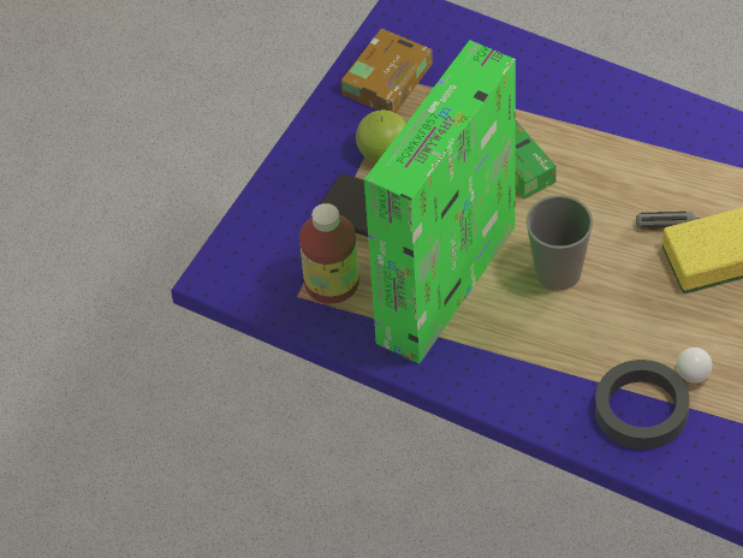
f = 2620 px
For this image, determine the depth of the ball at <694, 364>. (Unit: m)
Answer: 2.92 metres.
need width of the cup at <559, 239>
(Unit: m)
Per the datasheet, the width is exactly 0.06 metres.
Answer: 0.06 metres.
